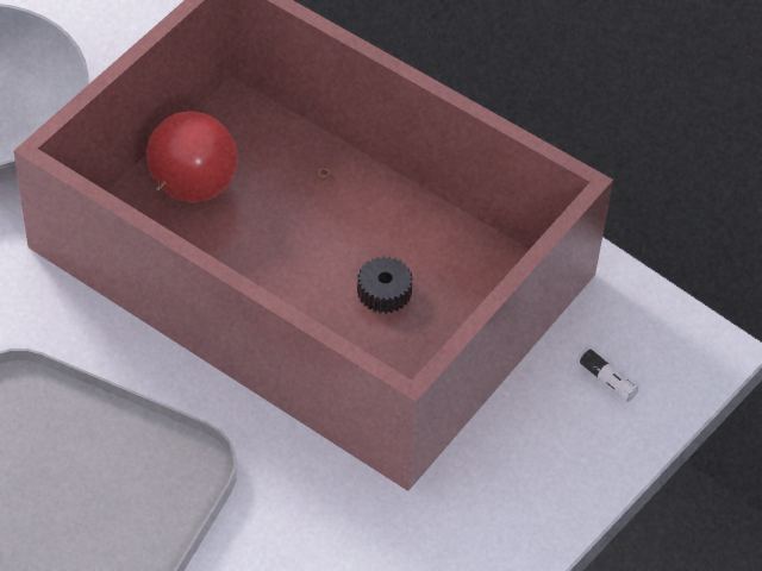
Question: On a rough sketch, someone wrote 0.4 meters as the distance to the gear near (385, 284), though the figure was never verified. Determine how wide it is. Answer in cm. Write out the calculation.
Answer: Depth ≈ 172.5 cm
Edge pixels: (357, 284), (411, 284)
Size in pixels = 411 - 357 = 54 px
Focal length ≈ 2180 px
True size = depth × size in pixels / focal length = 172.5 × 54 / 2180 = 4.3 cm
